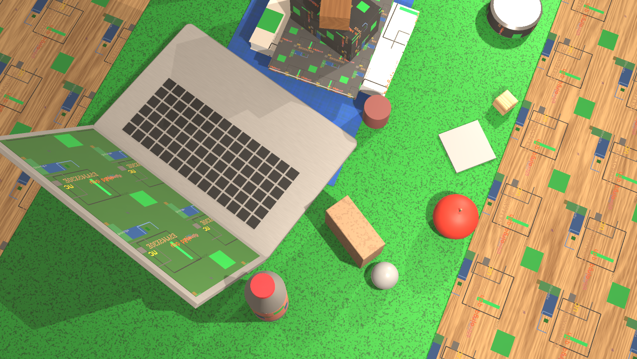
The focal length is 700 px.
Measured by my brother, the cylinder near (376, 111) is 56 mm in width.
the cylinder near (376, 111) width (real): 56 mm
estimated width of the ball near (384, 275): 54 mm
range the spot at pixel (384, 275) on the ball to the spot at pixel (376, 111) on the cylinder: 350 mm
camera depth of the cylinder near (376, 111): 1477 mm
